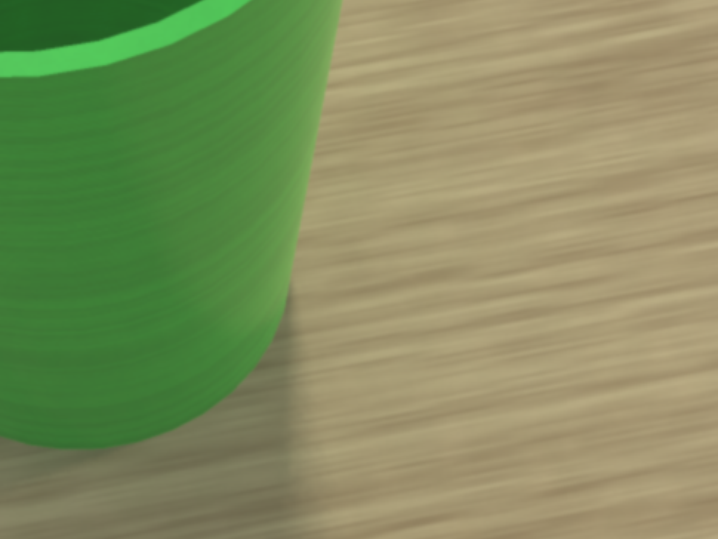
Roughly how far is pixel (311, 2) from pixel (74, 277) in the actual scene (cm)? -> 4.6 cm
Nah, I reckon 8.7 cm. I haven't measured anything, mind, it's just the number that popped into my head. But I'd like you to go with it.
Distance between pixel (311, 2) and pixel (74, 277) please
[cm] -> 4.6 cm
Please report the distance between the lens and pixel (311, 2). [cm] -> 32.4 cm
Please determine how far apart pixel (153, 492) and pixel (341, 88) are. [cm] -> 6.7 cm
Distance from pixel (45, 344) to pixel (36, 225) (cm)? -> 3.2 cm
